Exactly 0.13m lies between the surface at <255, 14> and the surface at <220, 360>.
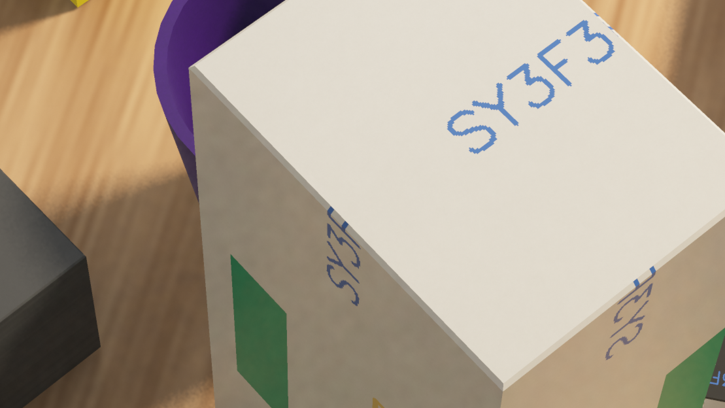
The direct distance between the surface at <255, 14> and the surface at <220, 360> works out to 0.13m.
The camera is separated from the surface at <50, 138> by 0.865m.
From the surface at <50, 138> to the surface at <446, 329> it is 0.327m.
